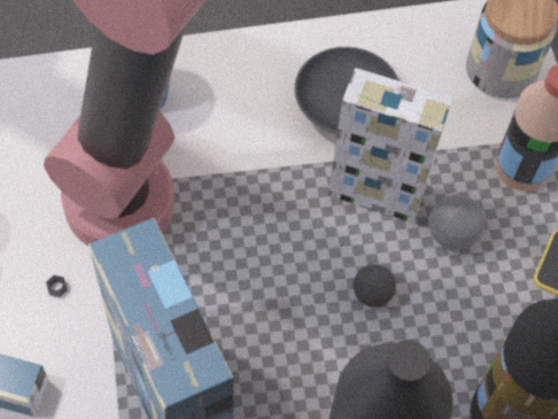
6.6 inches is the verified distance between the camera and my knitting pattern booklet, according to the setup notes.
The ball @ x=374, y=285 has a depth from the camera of 43.2 inches.
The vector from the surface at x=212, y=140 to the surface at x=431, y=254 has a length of 10.4 inches.
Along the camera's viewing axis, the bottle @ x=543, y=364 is 35.1 inches out.
